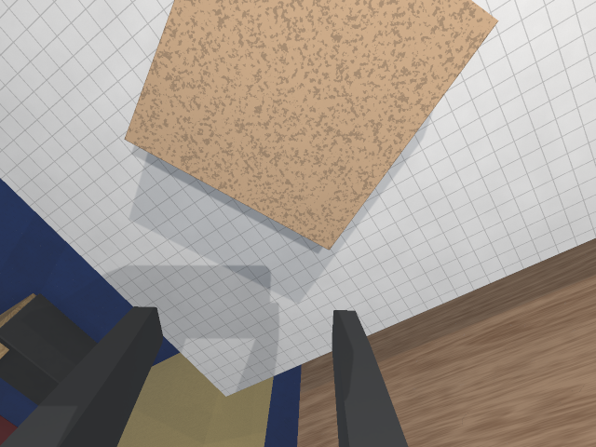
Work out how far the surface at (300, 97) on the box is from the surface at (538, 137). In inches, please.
9.3

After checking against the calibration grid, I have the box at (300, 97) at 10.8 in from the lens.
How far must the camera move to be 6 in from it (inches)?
4.8

